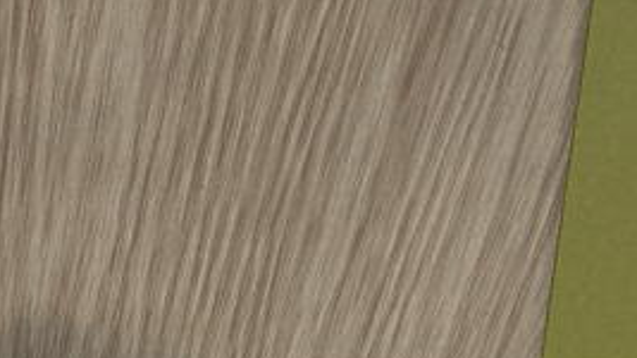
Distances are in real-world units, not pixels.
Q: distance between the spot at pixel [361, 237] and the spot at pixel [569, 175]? ~46 millimeters
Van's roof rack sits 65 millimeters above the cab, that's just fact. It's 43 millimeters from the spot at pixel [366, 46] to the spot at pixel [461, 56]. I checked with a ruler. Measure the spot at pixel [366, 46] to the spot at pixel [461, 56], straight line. 43 millimeters
